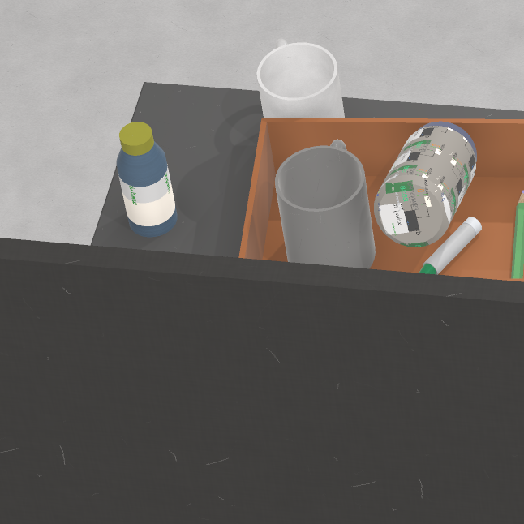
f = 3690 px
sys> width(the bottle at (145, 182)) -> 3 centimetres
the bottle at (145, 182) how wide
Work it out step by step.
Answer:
Actual size ~ 3.0 cm (your figure)
So the width is 3.0 cm.
